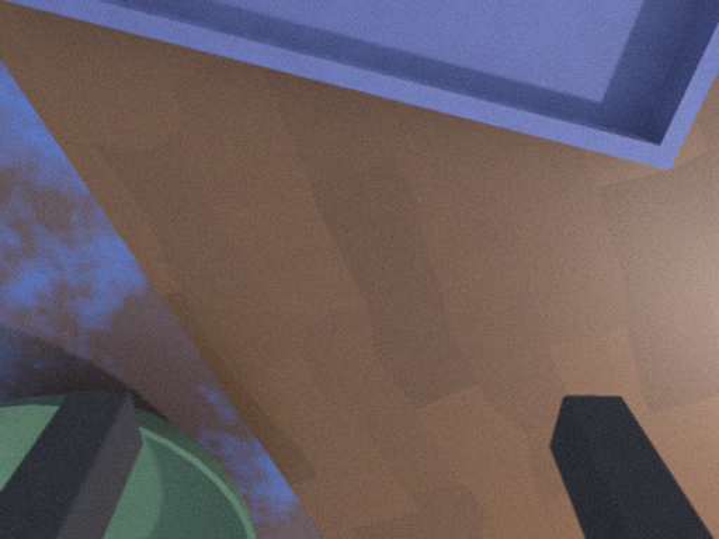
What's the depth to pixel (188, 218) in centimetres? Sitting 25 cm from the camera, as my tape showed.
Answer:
25 cm
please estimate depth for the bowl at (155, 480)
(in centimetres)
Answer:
Around 31 cm
